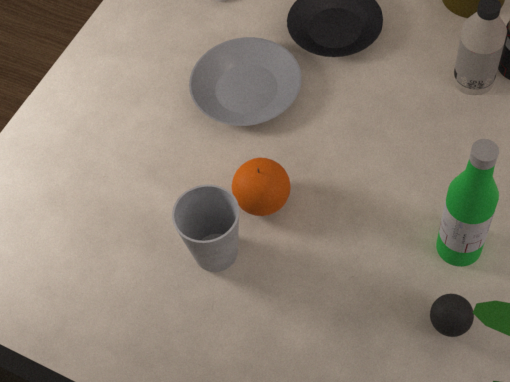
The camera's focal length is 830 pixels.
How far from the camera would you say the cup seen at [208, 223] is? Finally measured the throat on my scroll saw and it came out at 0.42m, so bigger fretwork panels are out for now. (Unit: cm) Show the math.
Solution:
Real size ≈ 8.1 cm
Opposite edges: (175, 228), (238, 228)
Size in the image = 238 - 175 = 63 px
Distance = focal length * real size / size in the image = 830 * 8.1 / 63 = 106.7 cm
